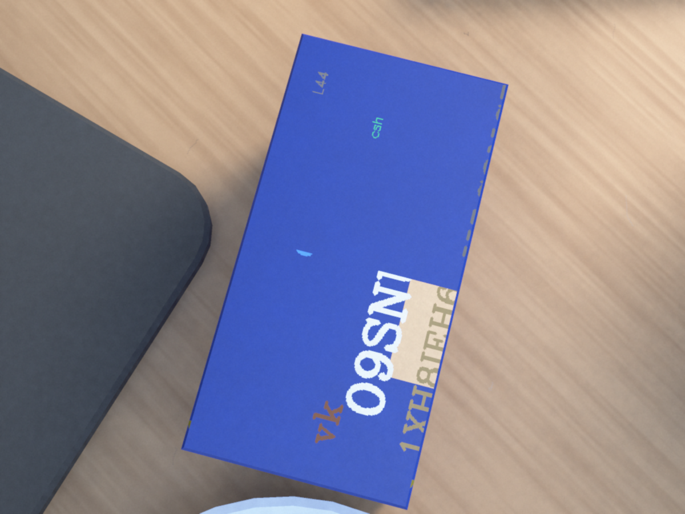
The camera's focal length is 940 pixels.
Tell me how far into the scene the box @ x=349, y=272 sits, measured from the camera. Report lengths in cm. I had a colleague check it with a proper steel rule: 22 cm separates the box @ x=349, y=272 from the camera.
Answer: 22 cm
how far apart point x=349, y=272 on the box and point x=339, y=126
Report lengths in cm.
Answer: Approx. 3.6 cm
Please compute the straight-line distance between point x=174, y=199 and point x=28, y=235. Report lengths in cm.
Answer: Approx. 4.4 cm
